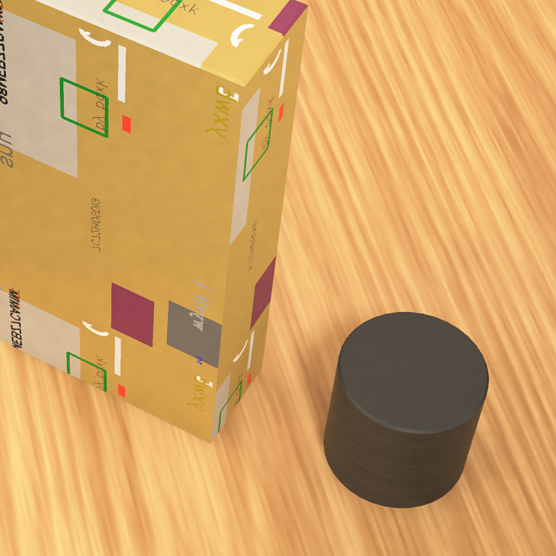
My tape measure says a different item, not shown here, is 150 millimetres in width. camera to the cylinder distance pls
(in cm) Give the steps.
True span ~ 4.6 cm
Edge pixels: (333, 389), (474, 430)
Apparent span = sqrt((474 - 333)**2 + (430 - 389)**2) = 147 px
Focal length ~ 1670 px
Distance from the camera = focal length * true span / apparent span = 1670 * 4.6 / 147 = 52.3 cm
